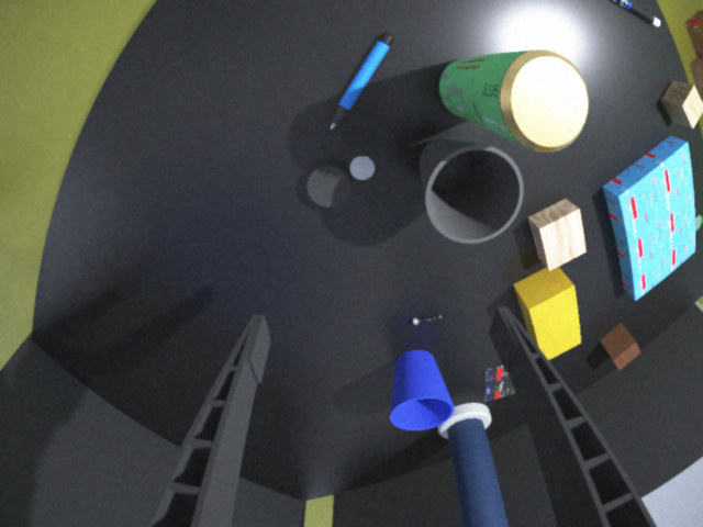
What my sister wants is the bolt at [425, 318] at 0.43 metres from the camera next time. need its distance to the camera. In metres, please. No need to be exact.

0.36

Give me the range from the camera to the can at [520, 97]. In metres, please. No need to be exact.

0.12

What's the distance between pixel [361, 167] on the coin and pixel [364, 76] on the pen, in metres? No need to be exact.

0.08

